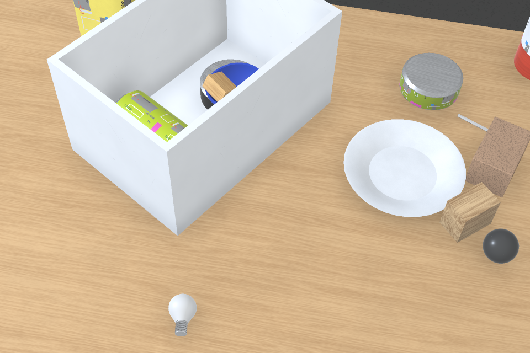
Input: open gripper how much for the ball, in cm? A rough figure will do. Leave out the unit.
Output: 4
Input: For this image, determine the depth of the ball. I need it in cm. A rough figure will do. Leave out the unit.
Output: 94
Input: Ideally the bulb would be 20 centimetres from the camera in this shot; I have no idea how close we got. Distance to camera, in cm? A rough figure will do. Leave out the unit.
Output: 89
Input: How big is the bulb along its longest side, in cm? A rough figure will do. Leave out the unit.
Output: 5
